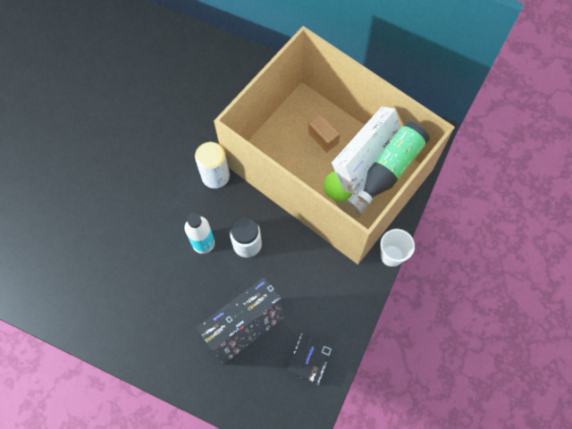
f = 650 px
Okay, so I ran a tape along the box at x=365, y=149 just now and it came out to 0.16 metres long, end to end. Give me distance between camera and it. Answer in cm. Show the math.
Real size = 16.0 cm (as stated)
Edge pixels: (341, 184), (390, 108)
Apparent size = √((390 - 341)² + (184 - 108)²) = 90 px
Depth = focal length · real size / apparent size = 650 · 16.0 / 90 = 115.6 cm
